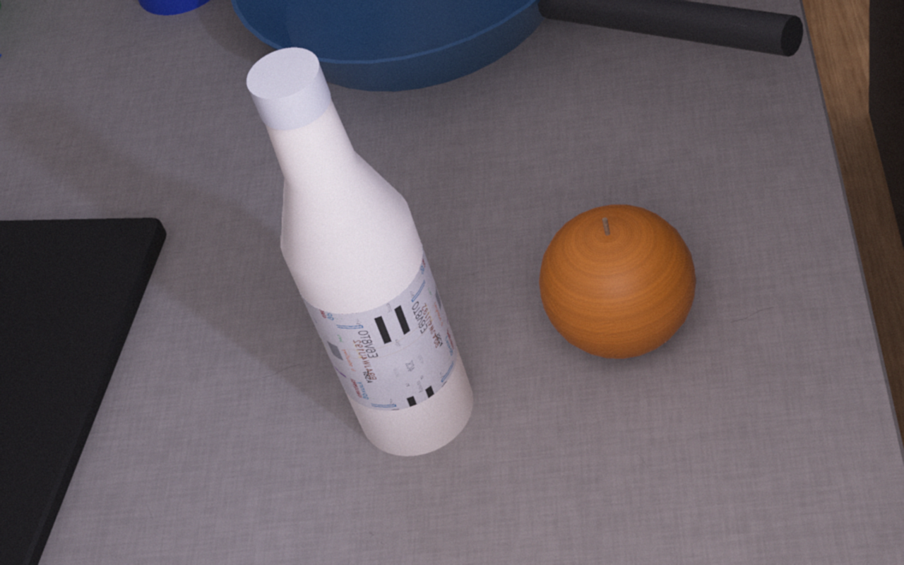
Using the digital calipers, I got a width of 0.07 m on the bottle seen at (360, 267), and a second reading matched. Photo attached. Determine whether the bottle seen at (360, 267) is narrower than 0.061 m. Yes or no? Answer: No.
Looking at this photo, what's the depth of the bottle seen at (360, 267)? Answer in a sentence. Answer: The range from the camera to the bottle seen at (360, 267) is 0.747 m.
